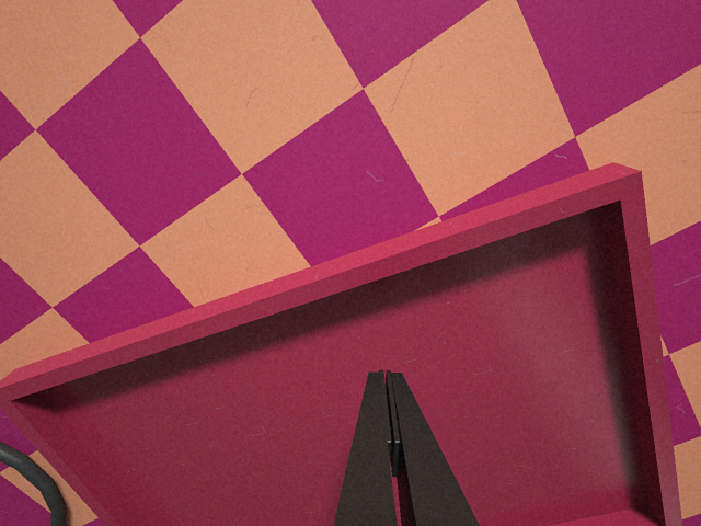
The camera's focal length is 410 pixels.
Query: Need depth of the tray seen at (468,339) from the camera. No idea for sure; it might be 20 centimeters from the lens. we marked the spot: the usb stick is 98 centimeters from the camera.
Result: 15.8 centimeters
